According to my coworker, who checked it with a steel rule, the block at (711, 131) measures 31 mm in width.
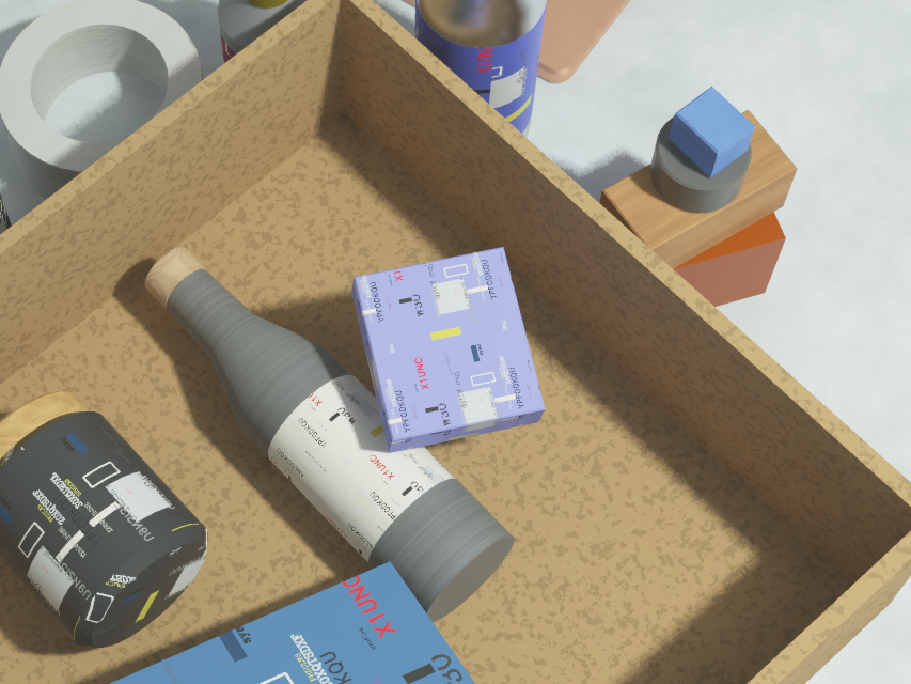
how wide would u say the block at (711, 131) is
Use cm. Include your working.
True span = 3.1 cm (from the question)
So the width is 3.1 cm.
